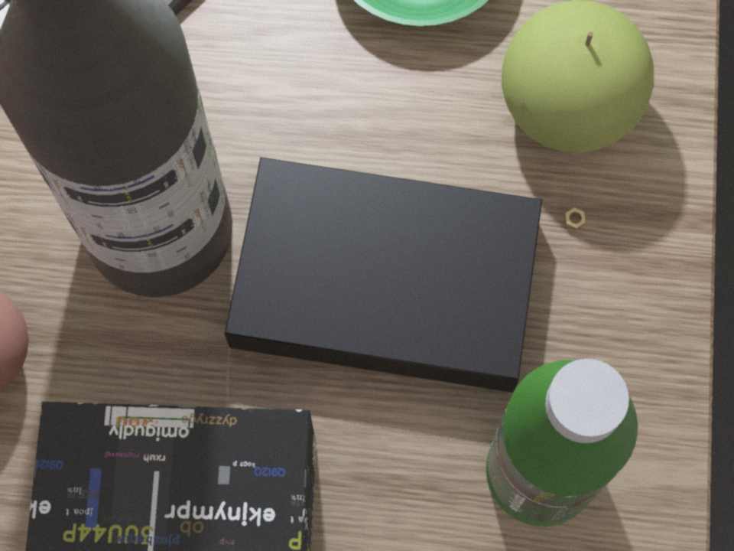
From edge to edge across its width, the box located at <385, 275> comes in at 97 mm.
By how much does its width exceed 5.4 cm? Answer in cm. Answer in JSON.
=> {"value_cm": 4.3}
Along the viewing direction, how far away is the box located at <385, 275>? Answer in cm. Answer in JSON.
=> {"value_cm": 67.7}
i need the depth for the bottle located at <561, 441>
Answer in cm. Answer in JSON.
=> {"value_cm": 54.3}
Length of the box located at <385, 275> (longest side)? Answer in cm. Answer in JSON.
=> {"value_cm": 14.3}
